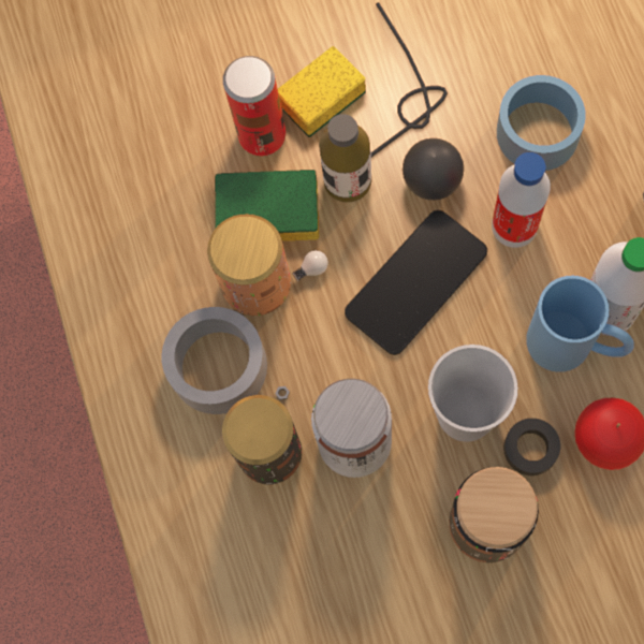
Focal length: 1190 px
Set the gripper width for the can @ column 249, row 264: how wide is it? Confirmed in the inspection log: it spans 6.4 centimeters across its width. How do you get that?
Physical span ≈ 6.4 cm, as given
So the width is 6.4 cm.
